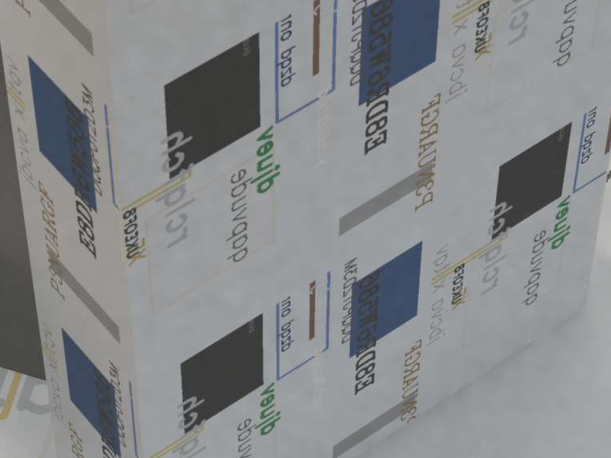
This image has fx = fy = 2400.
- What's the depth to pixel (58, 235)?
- About 0.685m
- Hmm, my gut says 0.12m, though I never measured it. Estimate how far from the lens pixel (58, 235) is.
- About 0.685m
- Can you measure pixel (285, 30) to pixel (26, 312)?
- About 0.263m
